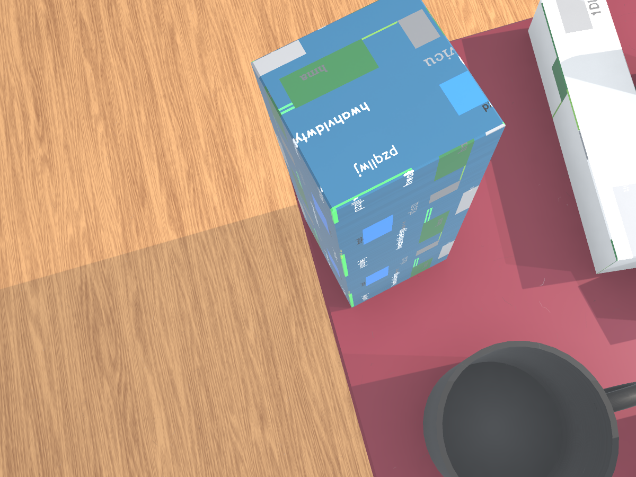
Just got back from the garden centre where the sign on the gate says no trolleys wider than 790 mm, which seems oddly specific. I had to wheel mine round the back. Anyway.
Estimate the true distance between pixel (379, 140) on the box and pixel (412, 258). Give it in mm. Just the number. 146
